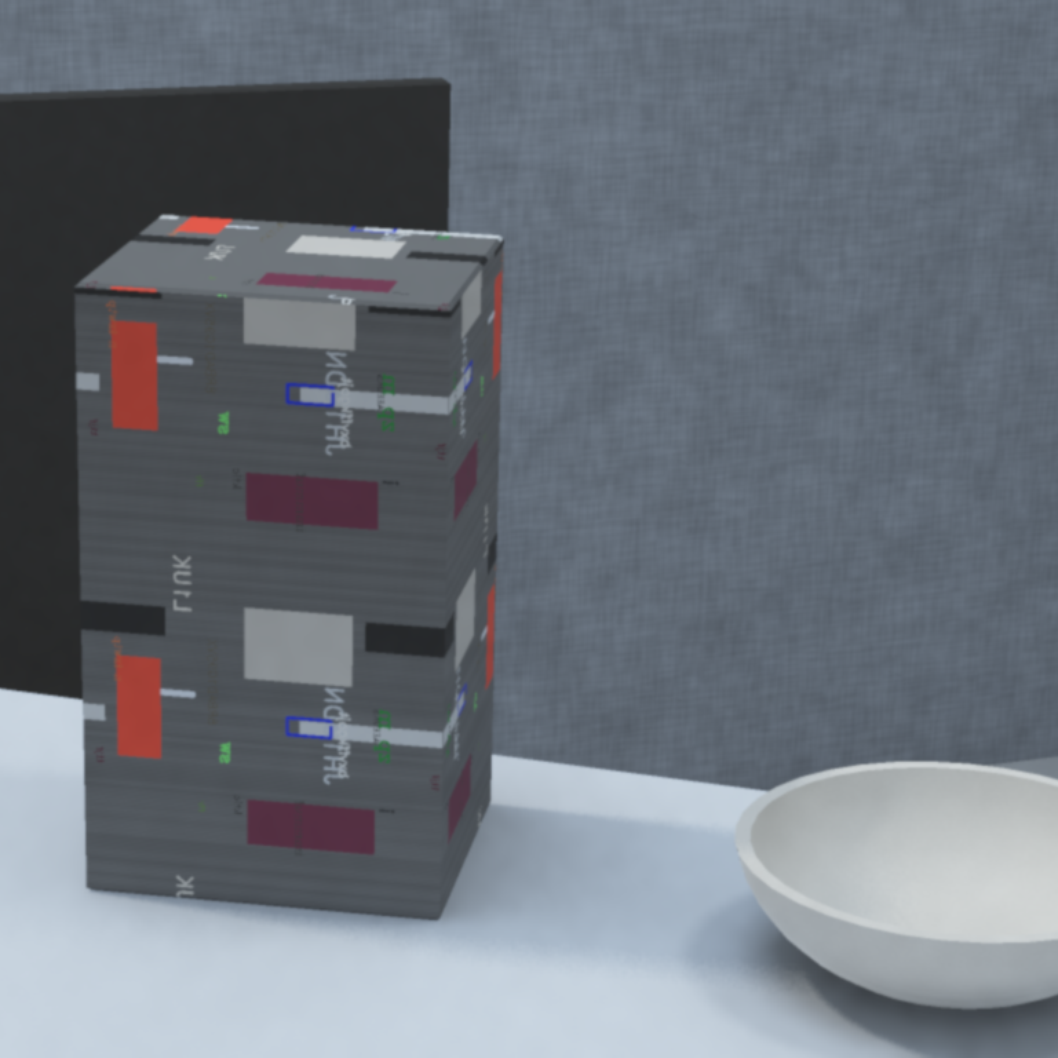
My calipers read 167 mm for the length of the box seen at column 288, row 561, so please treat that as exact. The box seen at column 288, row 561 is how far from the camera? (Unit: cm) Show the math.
Physical size ~ 16.7 cm (given)
Edges: (274, 906), (290, 223)
Apparent size = sqrt((290 - 274)**2 + (906 - 223)**2) = 683 px
Focal length ~ 3200 px
Depth = focal length * physical size / apparent size = 3200 * 16.7 / 683 = 78.2 cm
